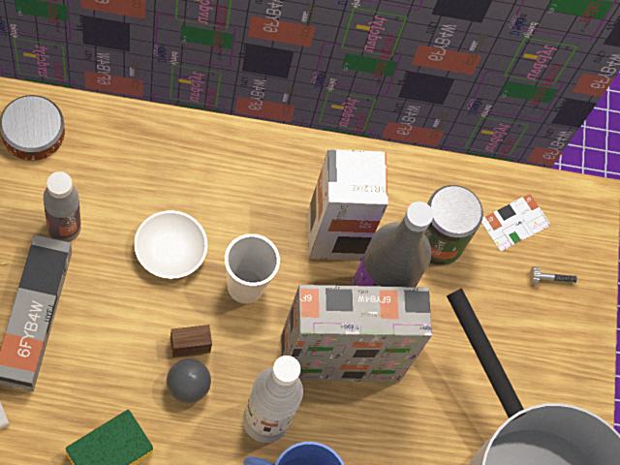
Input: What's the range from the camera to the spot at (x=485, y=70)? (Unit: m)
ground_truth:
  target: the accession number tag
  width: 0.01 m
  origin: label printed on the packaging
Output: 2.07
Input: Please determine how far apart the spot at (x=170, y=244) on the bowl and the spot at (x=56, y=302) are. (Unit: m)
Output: 0.17
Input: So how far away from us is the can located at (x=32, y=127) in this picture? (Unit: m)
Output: 1.77
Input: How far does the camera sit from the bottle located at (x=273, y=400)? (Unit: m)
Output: 1.54
